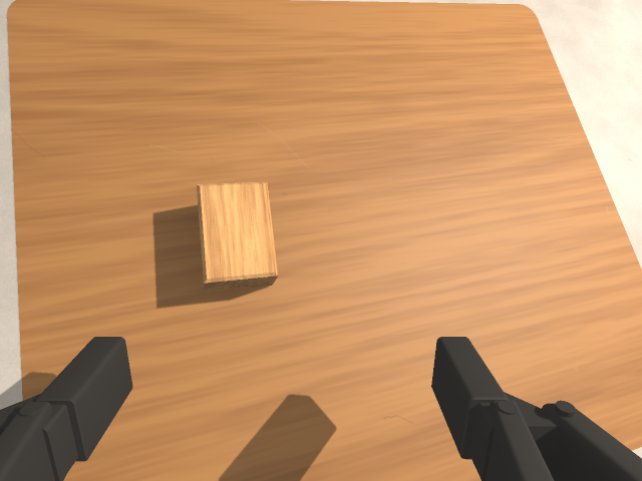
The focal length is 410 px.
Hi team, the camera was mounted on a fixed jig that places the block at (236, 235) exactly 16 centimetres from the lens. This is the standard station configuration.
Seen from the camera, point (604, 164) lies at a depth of 25 centimetres.
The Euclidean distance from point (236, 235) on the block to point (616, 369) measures 20 centimetres.
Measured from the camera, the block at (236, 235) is 16 centimetres away.
